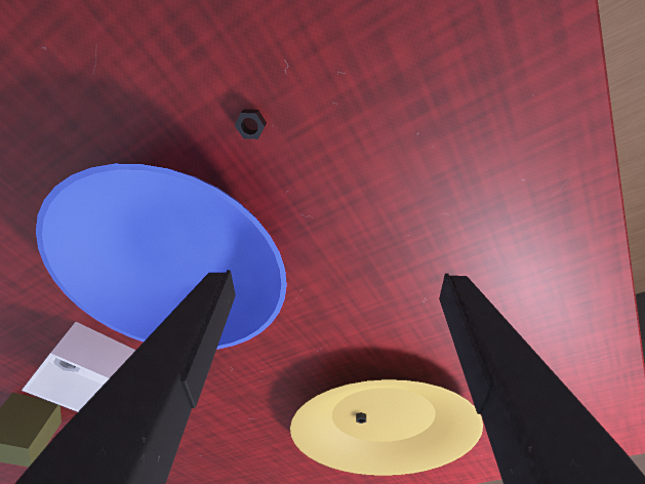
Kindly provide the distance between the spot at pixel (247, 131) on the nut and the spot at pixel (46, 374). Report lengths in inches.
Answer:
11 in
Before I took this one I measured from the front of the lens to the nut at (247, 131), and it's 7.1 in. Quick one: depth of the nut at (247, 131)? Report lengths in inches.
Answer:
7.1 in
